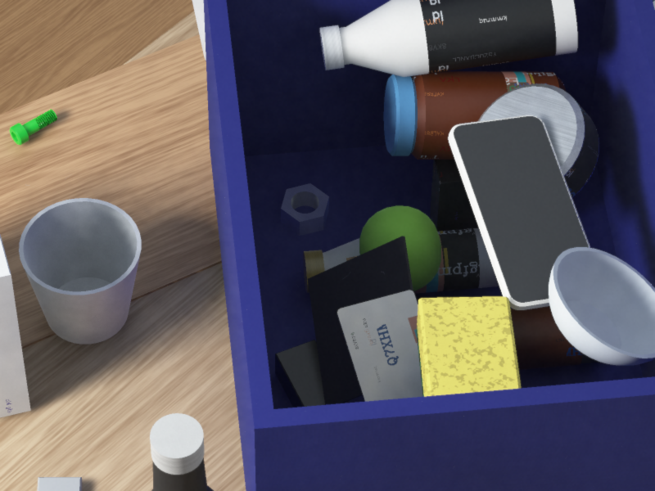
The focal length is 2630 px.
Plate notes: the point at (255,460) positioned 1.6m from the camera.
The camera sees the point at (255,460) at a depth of 1.6m.
